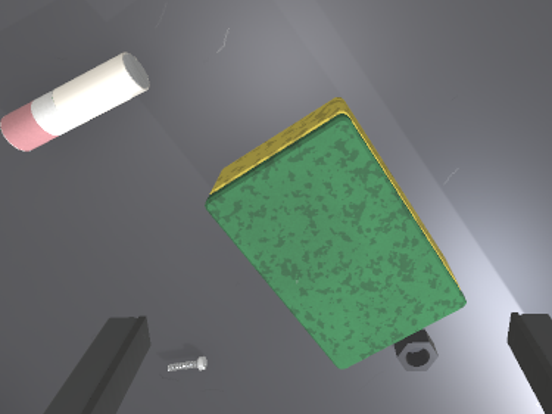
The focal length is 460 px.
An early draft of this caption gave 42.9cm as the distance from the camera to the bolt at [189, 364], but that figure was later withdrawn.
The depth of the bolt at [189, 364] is 22cm.
